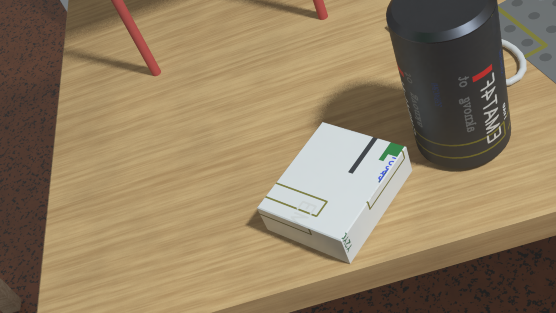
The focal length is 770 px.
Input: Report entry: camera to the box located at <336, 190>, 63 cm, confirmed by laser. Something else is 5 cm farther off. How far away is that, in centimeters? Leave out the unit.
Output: 68
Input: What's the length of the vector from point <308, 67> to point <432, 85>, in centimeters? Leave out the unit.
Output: 23.6
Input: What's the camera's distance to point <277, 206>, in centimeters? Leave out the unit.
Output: 63.7
